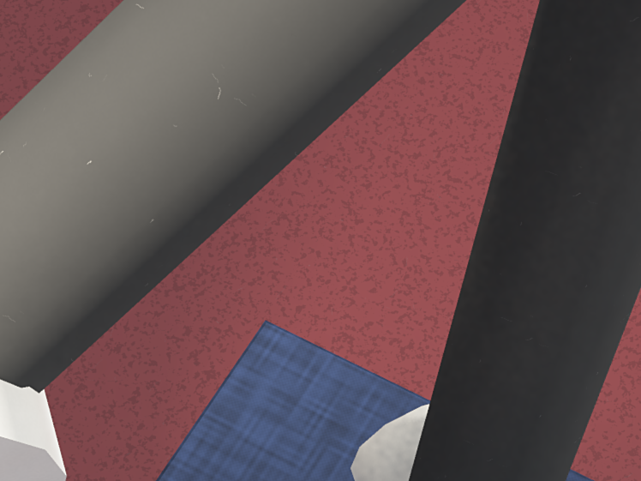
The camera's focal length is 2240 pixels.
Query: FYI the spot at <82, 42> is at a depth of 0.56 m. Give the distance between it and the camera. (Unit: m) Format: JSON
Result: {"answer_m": 0.56}
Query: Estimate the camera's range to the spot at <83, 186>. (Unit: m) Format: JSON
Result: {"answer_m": 0.549}
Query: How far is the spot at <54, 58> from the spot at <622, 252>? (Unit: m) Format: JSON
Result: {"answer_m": 1.757}
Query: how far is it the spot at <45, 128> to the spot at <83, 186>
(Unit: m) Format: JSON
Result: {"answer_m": 0.018}
